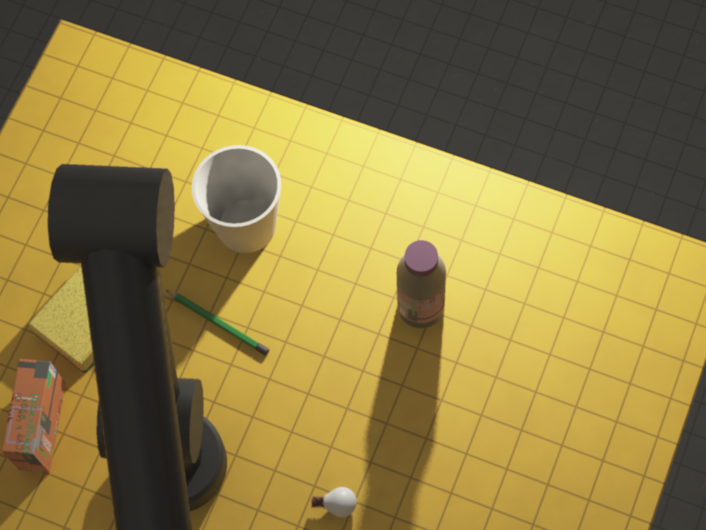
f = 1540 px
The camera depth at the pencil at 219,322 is 1.47 meters.
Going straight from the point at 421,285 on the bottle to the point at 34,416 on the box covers 0.36 meters.
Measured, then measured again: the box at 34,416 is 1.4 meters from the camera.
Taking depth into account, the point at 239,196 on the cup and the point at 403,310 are 0.21 meters apart.
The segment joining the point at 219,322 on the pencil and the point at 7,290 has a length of 0.21 meters.
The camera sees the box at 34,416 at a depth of 1.4 meters.
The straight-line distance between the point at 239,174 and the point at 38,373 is 0.27 meters.
